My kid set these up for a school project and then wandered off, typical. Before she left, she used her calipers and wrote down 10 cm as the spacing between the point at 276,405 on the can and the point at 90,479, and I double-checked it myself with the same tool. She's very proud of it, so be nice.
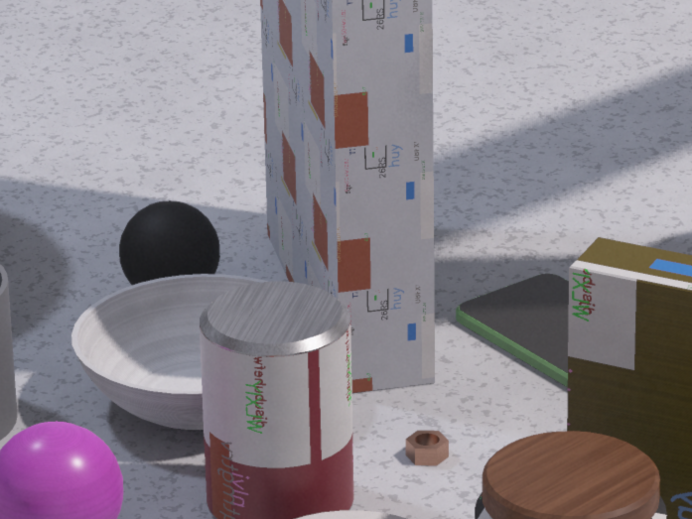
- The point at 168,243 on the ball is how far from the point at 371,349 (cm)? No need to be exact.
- 15 cm
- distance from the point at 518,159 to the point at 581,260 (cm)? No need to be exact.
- 52 cm
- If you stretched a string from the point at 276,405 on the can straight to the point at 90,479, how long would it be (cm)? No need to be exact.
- 10 cm
